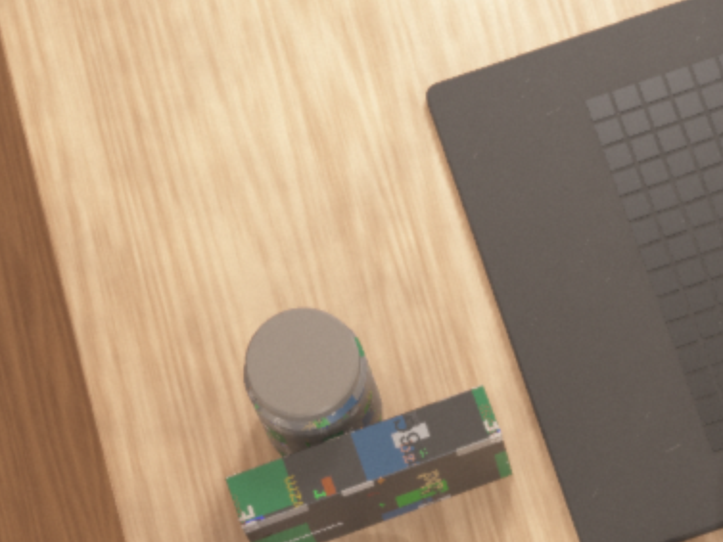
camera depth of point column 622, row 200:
2.6 metres
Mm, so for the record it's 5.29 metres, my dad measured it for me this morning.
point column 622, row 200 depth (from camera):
5.29 metres
